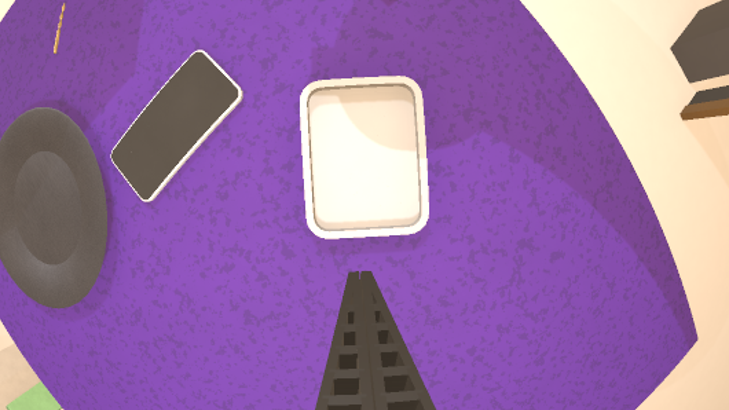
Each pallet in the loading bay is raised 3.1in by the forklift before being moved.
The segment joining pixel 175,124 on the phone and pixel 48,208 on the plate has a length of 8.2in.
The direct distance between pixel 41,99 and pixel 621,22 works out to 66.2in.
